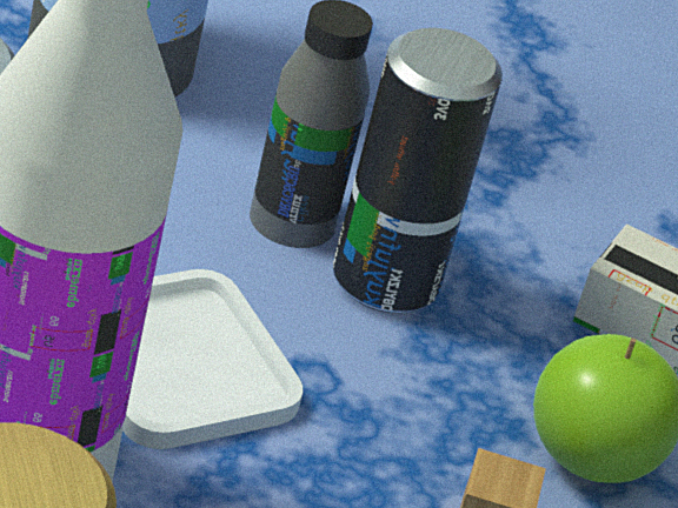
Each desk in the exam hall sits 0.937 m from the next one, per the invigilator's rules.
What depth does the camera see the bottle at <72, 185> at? about 0.95 m
